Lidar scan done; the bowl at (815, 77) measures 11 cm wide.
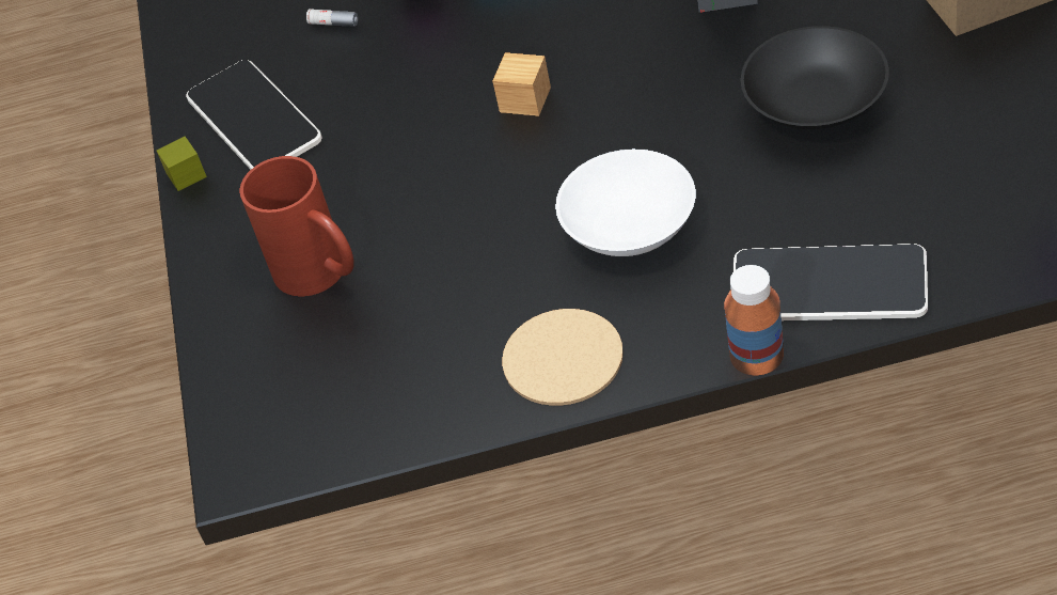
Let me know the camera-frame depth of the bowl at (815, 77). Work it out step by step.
Physical size ≈ 11.0 cm (given)
Edge pixels: (741, 77), (887, 77)
Size in pixels = 887 - 741 = 146 px
Focal length ≈ 1850 px
Distance = focal length · physical size / size in pixels = 1850 · 11.0 / 146 = 139.4 cm
